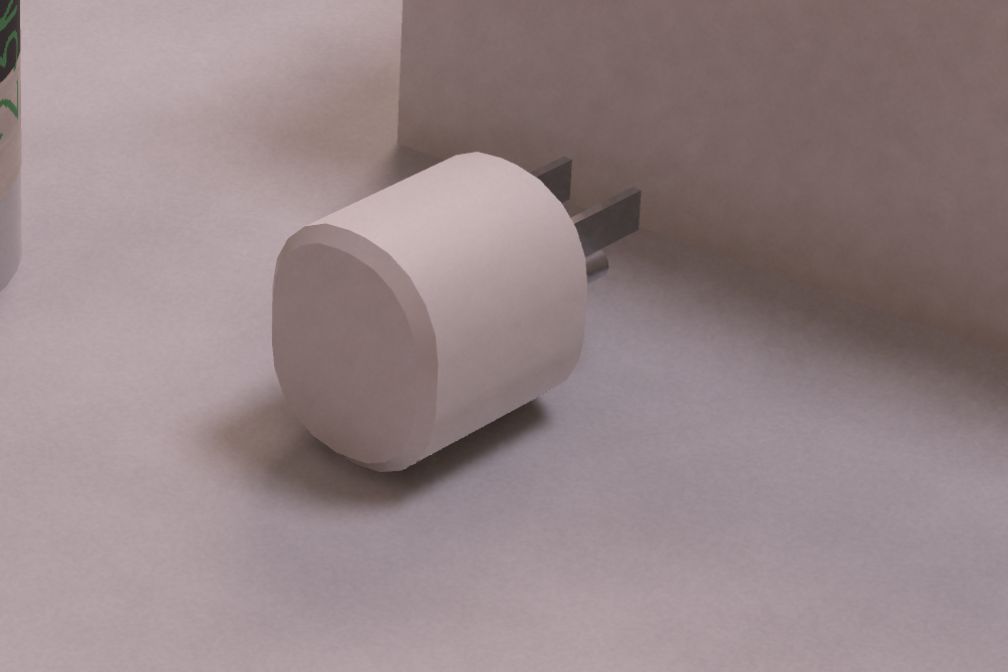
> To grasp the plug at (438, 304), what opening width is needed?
3.4 centimeters
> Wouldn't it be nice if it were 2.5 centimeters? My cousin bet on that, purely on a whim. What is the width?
3.4 centimeters
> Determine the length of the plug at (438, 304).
5.8 centimeters
